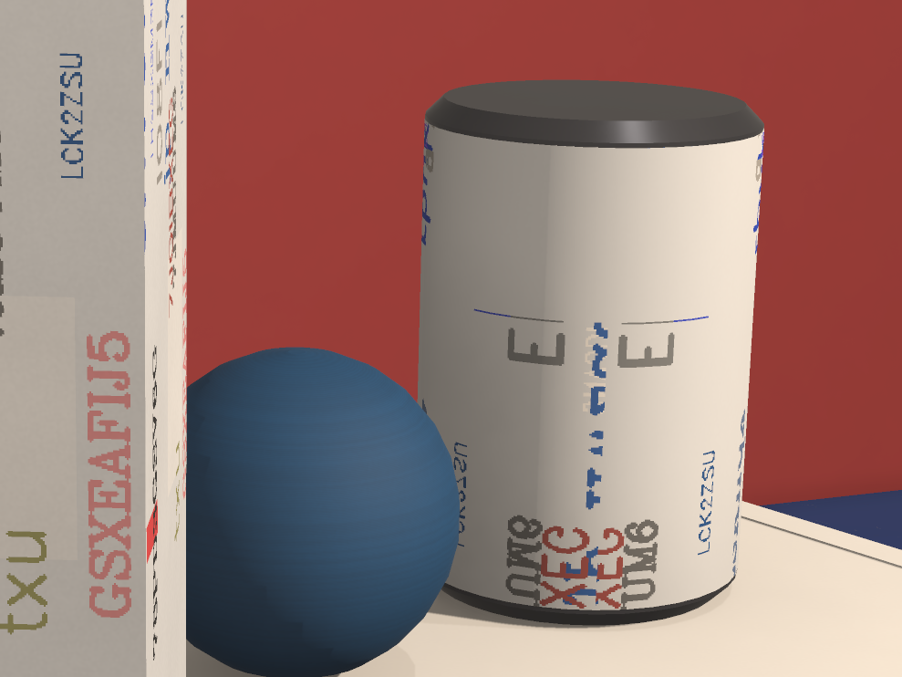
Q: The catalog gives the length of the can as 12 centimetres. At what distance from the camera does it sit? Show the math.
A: Real size ≈ 12.0 cm (as stated)
Opposite edges: (581, 624), (595, 80)
Apparent size = sqrt((595 - 581)^2 + (624 - 80)^2) = 544 px
Focal length ≈ 2400 px
Distance from the camera = focal length * real size / apparent size = 2400 * 12.0 / 544 = 52.9 cm
